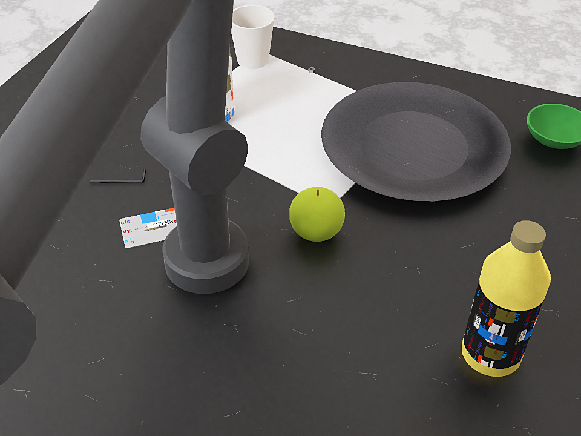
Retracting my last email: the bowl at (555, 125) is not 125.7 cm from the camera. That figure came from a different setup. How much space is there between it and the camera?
113.9 cm
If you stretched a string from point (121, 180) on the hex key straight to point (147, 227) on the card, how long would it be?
9.9 cm
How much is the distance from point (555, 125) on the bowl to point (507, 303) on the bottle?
48 cm
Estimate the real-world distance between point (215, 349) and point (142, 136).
24.7 cm
